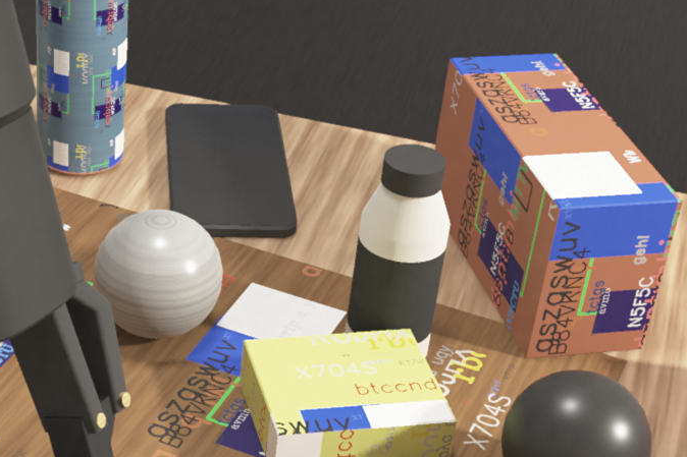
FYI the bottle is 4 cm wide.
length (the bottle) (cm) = 9
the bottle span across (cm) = 4
